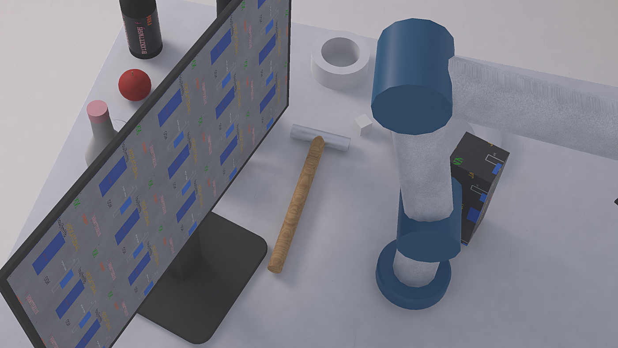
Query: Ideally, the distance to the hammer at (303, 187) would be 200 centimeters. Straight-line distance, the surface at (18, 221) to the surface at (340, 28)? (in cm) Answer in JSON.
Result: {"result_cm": 113.3}
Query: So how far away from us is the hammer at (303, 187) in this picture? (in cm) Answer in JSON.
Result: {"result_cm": 149.5}
